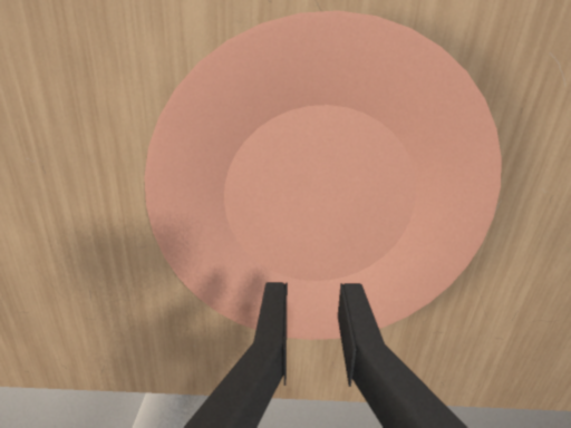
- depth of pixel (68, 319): 29 cm
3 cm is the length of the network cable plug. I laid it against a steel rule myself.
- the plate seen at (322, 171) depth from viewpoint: 23 cm
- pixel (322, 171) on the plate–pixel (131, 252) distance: 16 cm
